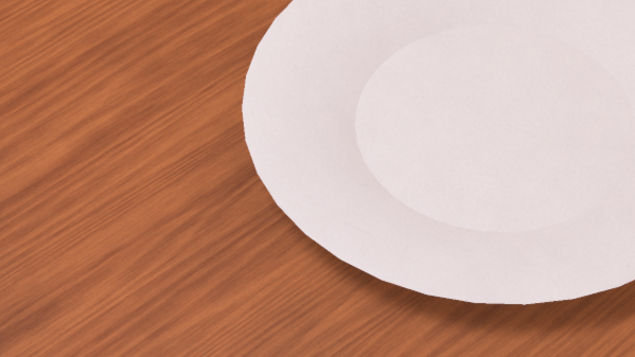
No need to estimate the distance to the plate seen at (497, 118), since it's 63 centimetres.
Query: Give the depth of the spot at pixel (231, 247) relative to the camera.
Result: 59.9 centimetres
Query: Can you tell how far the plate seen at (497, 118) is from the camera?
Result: 63 centimetres
